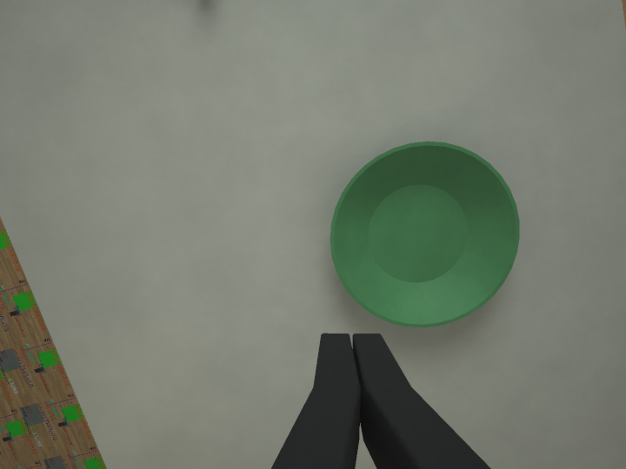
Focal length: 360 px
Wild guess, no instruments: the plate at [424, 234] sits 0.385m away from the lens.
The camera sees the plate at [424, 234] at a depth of 0.303m.
